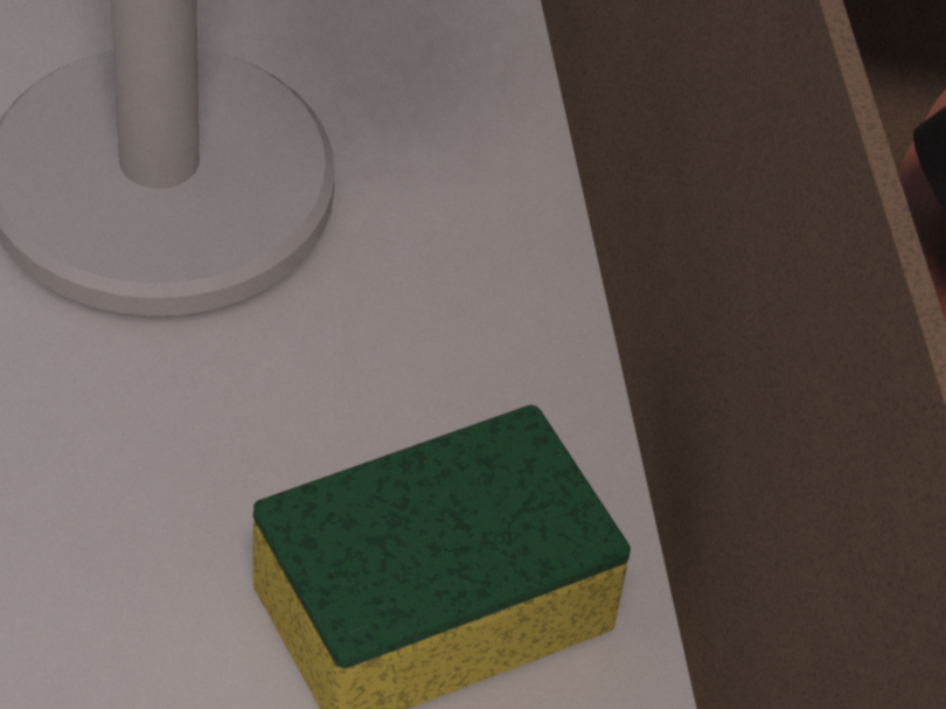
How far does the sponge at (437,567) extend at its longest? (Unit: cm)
About 9.4cm.
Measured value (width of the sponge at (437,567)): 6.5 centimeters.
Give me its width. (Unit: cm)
6.5cm.
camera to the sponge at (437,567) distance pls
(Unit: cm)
About 67cm.
